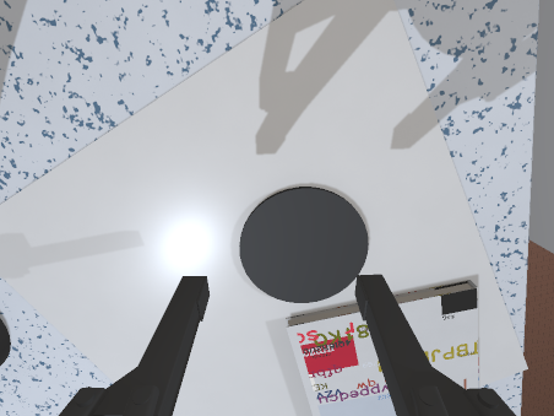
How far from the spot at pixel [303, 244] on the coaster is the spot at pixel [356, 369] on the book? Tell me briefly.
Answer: Looks like 115 mm.
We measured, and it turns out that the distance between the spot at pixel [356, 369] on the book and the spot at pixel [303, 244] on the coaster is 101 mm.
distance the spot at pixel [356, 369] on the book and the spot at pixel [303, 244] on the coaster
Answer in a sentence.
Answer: It's 101 mm, as stated.
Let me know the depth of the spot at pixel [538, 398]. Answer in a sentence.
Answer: The depth is 1212 mm.
